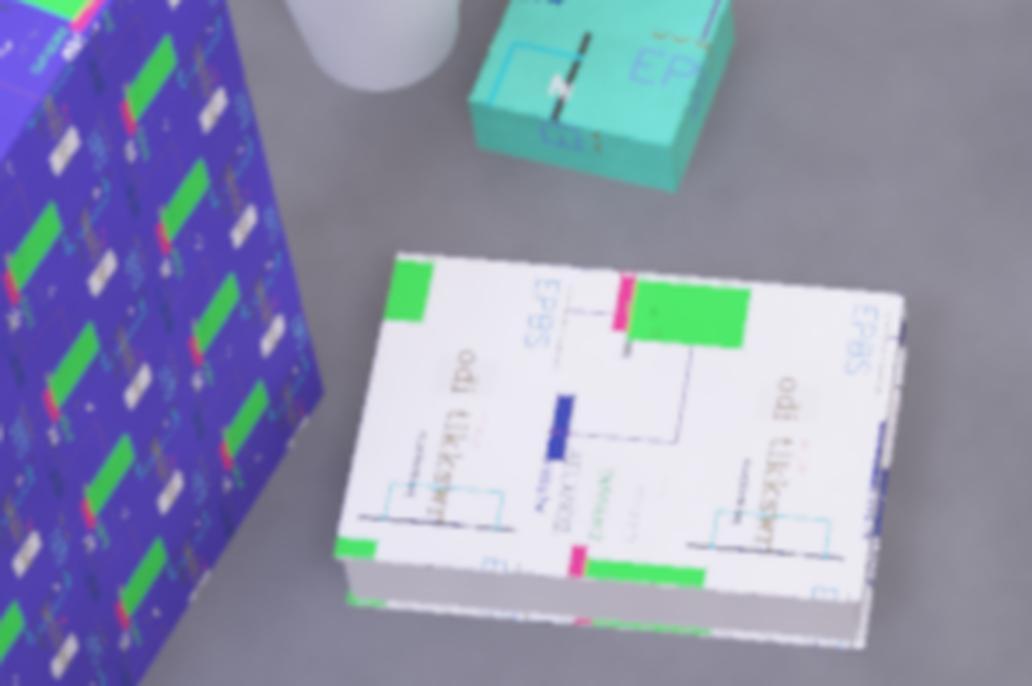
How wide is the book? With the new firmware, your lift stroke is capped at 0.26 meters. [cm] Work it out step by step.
Distance ≈ 168.9 cm
Edge pixels: (605, 626), (636, 273)
Size in pixels = √((636 − 605)² + (626 − 273)²) = 354 px
Focal length ≈ 4900 px
Real size = distance × size in pixels / focal length = 168.9 × 354 / 4900 = 12.2 cm
